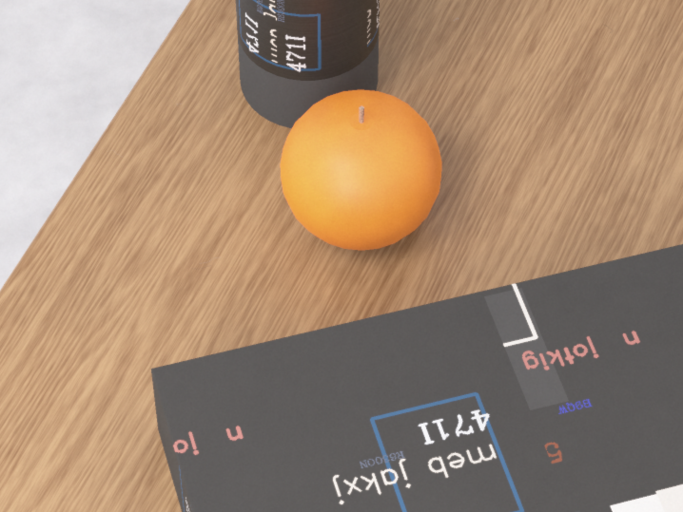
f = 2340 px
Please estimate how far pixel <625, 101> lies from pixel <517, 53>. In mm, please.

67 mm

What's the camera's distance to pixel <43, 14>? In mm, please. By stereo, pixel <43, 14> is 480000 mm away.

Roughly 2590 mm. The 480000 mm figure must have the wrong number or unit.

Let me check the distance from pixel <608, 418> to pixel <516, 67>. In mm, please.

274 mm

